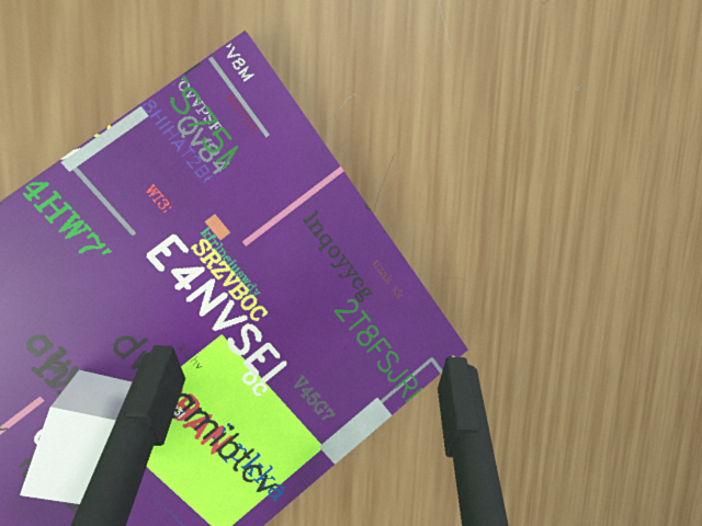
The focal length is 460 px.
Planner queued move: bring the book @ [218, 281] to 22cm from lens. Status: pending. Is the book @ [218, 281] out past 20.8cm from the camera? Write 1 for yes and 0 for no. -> 0
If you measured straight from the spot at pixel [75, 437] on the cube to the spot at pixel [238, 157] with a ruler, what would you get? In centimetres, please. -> 10cm
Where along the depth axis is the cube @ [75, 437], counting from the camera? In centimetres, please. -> 13.3cm
